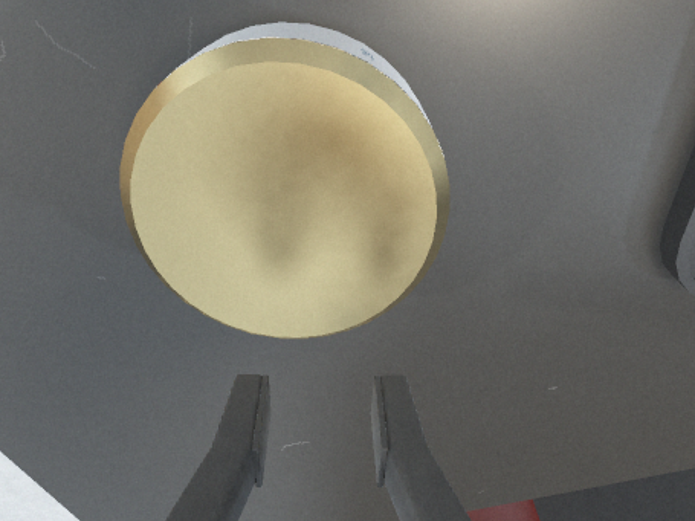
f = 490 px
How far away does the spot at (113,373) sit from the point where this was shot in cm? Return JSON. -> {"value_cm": 20.1}
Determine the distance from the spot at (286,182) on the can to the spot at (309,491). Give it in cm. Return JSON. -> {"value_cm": 18.5}
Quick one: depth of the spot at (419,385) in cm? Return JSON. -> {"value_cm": 20.7}
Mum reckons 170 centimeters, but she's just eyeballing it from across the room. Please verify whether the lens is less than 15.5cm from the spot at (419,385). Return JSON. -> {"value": false}
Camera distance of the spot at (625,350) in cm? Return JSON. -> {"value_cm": 19.8}
